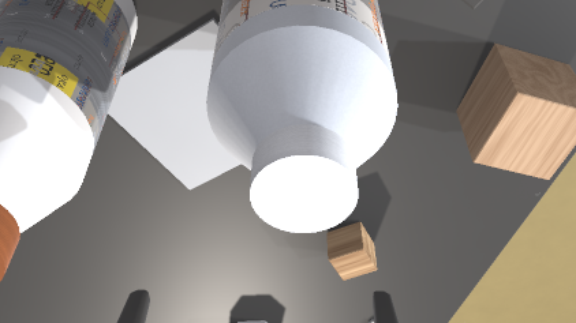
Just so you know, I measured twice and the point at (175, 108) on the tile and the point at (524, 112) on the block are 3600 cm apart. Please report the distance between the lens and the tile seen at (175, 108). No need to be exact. 31 cm
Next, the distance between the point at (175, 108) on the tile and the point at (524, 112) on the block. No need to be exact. I think there's been a mix-up: it looks like 16 cm, not 3600 cm.
